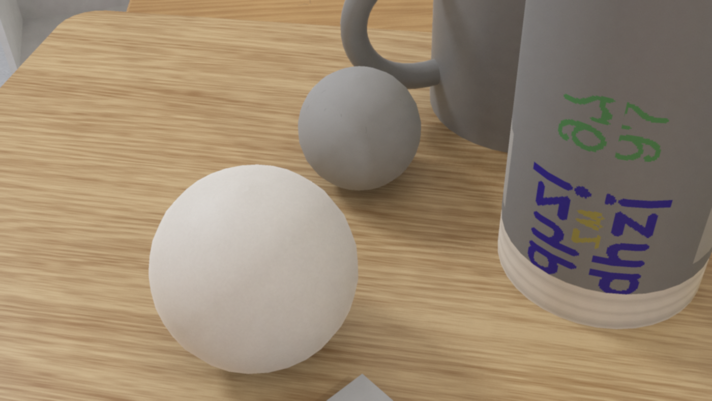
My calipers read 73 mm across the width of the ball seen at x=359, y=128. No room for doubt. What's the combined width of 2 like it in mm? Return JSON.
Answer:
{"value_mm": 146}
